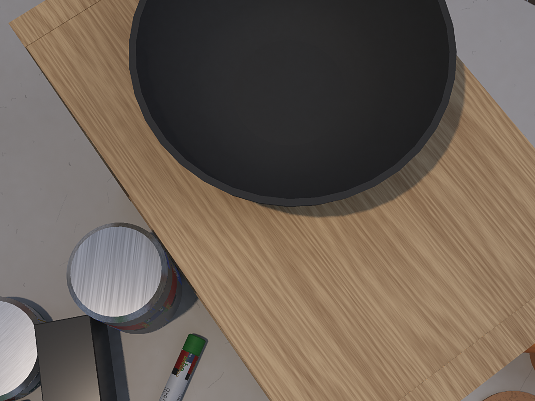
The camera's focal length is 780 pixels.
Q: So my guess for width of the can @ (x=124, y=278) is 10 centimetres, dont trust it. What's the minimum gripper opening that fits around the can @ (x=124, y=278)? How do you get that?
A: Depth ≈ 56.7 cm
Opposite edges: (103, 322), (148, 232)
Apparent size = √((148 − 103)² + (322 − 232)²) = 101 px
True size = depth × apparent size ÷ focal length = 56.7 × 101 ÷ 780 = 7.3 cm
